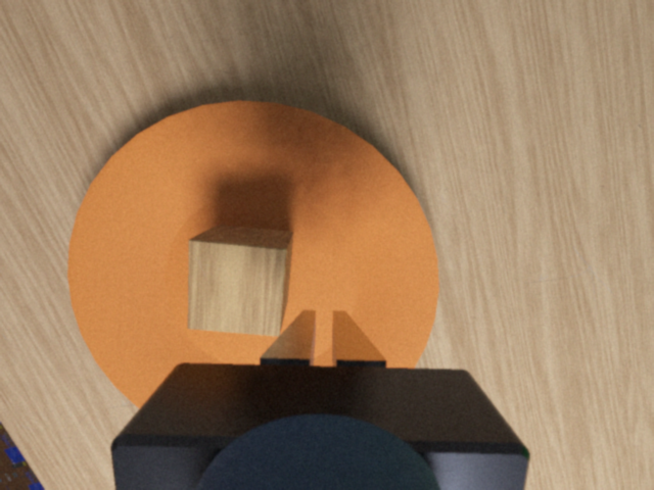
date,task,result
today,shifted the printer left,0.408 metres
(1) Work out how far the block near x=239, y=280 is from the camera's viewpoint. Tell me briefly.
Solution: I'd estimate 0.168 metres.
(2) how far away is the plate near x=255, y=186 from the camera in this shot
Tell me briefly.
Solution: Roughly 0.206 metres from the viewpoint.
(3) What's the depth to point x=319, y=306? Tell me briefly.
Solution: Roughly 0.226 metres.
